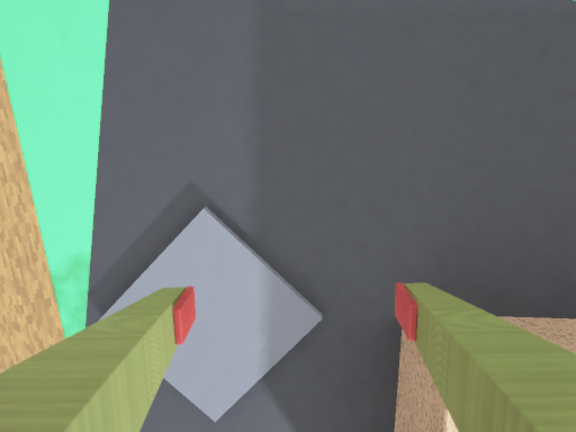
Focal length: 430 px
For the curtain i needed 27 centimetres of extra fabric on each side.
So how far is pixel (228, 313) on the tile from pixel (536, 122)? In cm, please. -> approx. 18.8 centimetres
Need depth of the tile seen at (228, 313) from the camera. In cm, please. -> approx. 23.1 centimetres
